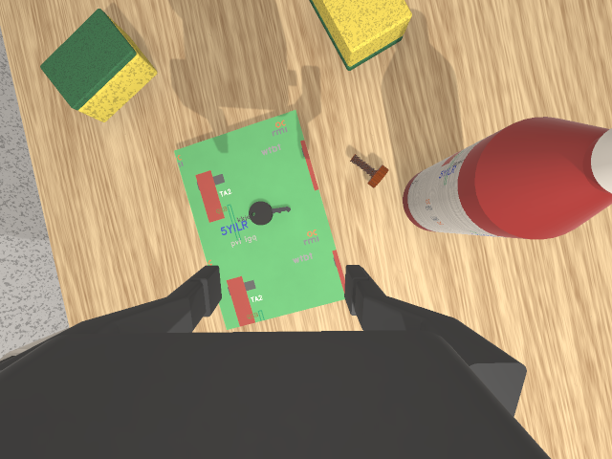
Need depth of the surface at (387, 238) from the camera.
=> 24.7 cm
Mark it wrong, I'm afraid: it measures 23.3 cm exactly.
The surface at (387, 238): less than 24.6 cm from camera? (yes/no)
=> yes
